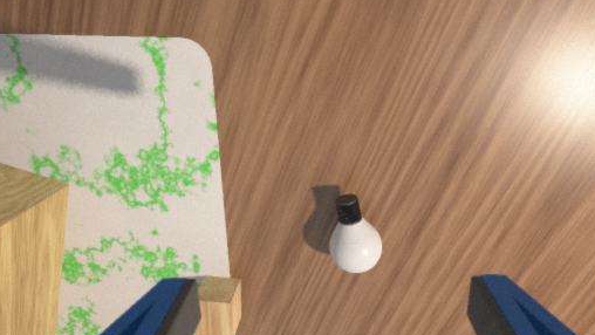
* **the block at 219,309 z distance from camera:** 0.23 m
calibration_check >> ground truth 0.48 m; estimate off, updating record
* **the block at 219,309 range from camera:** 0.48 m
